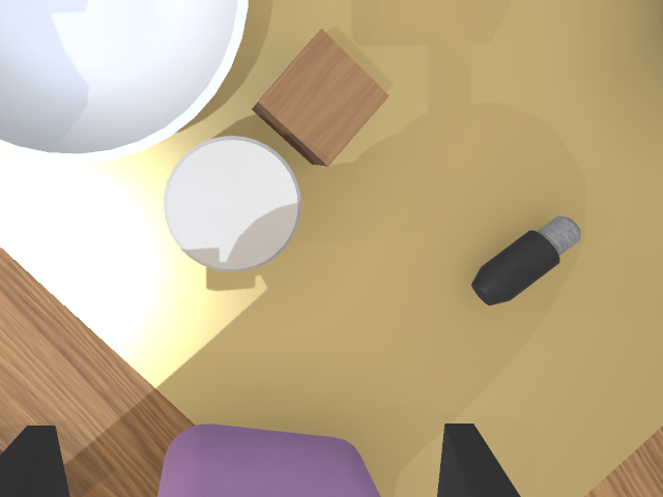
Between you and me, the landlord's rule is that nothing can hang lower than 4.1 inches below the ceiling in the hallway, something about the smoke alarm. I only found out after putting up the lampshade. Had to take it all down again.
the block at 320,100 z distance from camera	6.4 inches
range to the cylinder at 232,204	6 inches
